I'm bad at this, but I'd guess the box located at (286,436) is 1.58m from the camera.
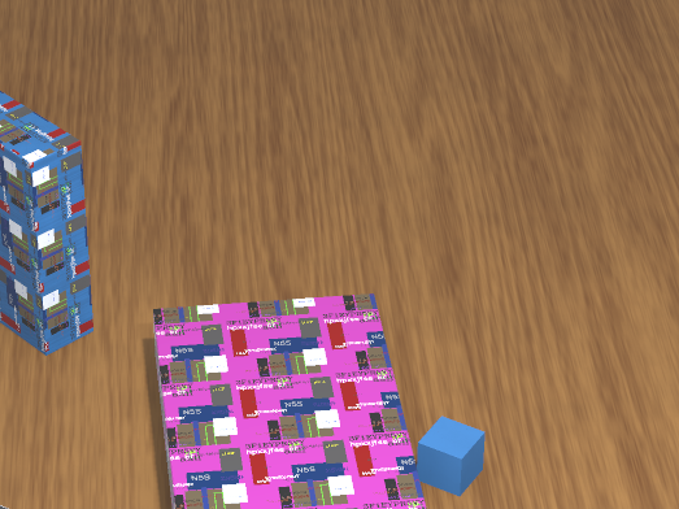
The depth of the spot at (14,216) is 2.09m.
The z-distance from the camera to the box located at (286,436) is 1.97m.
